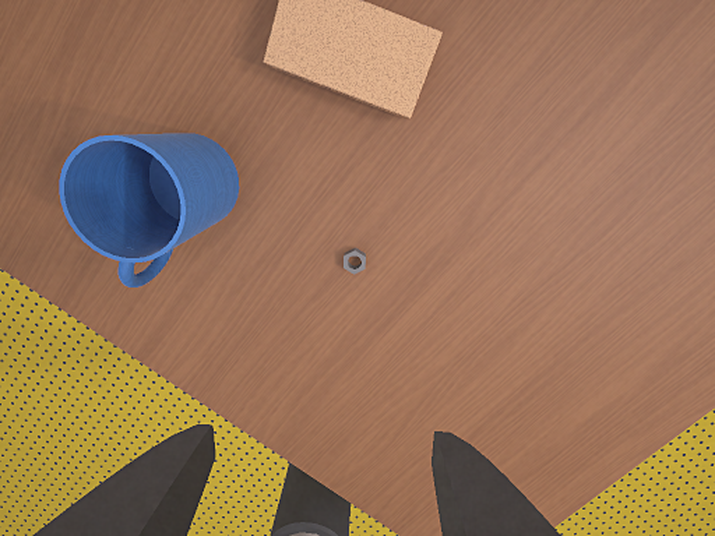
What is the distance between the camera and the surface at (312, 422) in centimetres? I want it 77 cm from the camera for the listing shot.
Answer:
44.1
